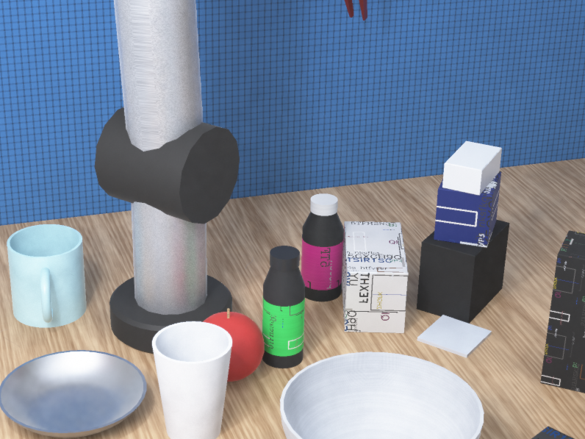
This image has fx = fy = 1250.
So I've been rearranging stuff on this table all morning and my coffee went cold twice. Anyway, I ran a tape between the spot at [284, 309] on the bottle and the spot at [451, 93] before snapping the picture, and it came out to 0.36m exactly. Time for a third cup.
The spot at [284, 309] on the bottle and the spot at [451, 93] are 0.36m apart.
